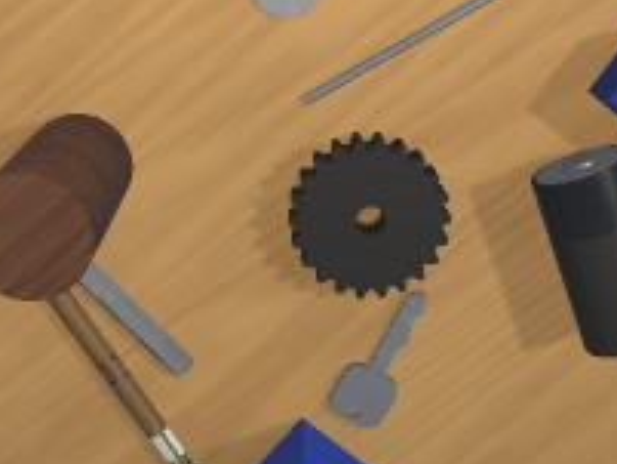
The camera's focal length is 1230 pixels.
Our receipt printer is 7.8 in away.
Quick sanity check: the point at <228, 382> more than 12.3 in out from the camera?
yes

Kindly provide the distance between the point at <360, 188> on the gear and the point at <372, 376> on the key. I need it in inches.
approximately 2.7 in

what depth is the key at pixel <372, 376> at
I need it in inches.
approximately 16.3 in

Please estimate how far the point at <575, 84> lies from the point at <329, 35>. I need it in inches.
approximately 3.2 in

